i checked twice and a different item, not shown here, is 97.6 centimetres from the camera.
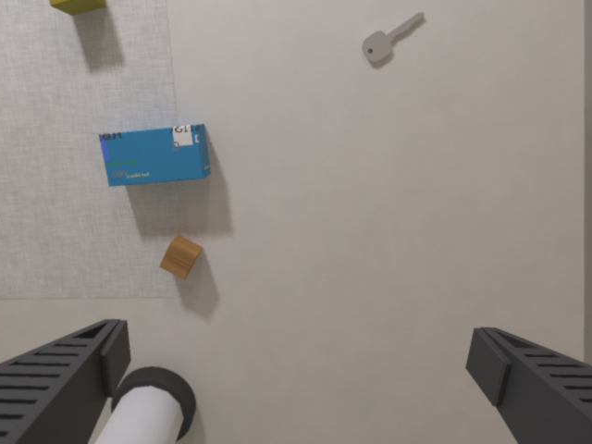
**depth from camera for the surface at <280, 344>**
41 centimetres.

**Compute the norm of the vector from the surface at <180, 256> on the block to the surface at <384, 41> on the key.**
25.6 centimetres.

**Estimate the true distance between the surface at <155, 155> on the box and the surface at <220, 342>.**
20.6 centimetres.

